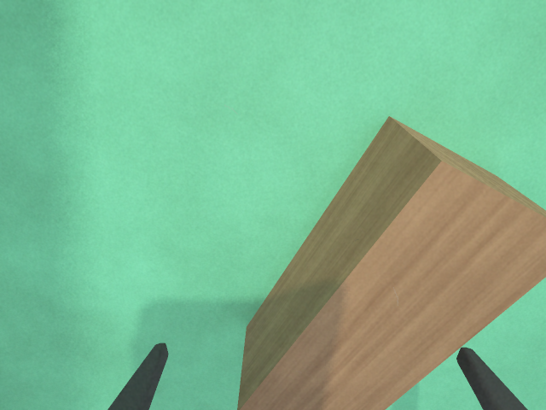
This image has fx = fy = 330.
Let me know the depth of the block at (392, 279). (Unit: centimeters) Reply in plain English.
Measured from the camera, the block at (392, 279) is 7.7 cm away.
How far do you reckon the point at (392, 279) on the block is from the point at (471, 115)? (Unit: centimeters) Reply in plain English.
The direct distance between the point at (392, 279) on the block and the point at (471, 115) works out to 5.4 cm.
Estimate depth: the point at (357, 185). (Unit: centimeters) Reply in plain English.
The point at (357, 185) sits 9.3 cm from the camera.
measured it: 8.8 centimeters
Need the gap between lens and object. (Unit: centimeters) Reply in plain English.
In camera coordinates, the point at (357, 185) has a depth of 8.8 cm.
